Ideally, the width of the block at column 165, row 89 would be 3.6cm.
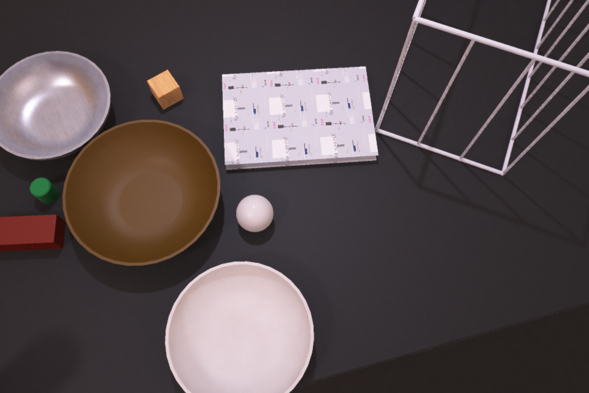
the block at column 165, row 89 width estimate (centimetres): 3
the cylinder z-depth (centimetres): 56.4
